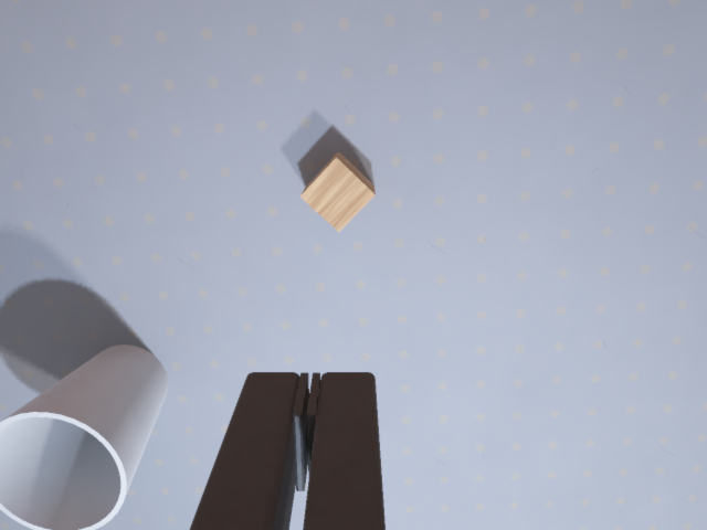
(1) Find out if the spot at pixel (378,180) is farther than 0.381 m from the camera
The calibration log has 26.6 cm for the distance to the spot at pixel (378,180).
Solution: No.
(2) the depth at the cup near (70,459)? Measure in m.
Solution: 0.268 m.
